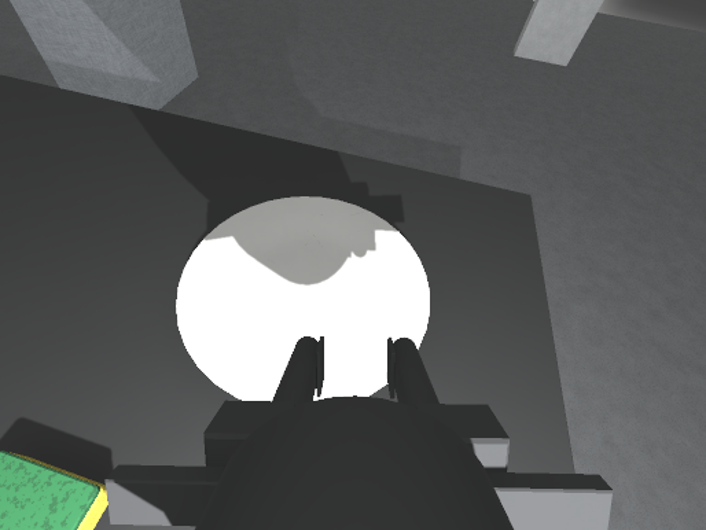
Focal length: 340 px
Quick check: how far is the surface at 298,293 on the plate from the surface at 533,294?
25.4 centimeters
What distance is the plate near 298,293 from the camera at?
33.8 centimeters
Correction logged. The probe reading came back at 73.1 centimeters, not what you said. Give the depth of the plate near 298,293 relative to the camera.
73.1 centimeters
